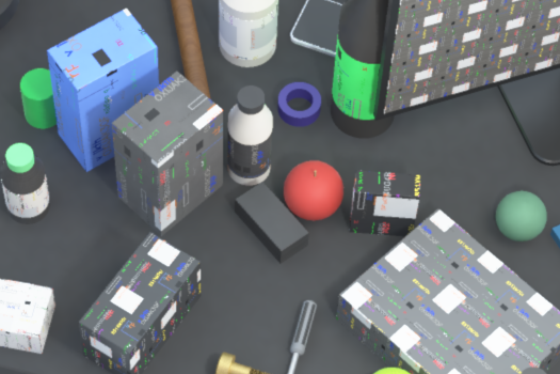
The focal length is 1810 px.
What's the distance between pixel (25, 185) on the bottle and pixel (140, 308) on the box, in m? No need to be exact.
0.2 meters
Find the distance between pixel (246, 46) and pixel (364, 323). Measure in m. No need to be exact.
0.4 meters
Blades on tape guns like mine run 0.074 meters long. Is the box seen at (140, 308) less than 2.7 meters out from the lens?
yes
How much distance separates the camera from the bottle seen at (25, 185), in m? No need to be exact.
2 meters
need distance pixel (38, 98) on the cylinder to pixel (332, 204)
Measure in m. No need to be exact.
0.4 meters
